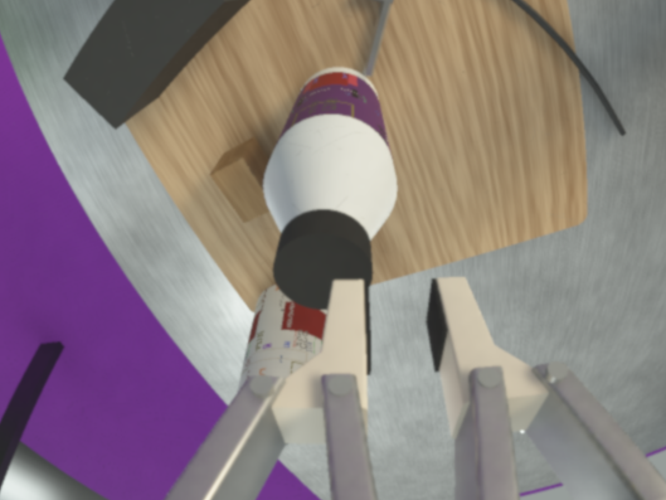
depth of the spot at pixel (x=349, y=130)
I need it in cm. The spot at pixel (x=349, y=130) sits about 14.4 centimetres away.
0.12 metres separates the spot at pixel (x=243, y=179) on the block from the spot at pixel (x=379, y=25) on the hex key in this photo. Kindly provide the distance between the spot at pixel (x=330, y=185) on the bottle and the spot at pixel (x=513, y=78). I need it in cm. It comes to 17.3 centimetres.
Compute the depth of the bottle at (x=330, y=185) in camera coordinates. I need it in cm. 12.2 centimetres.
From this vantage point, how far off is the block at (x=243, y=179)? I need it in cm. 23.3 centimetres.
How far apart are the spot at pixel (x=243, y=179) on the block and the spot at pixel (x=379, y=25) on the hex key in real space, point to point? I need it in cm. It's 12 centimetres.
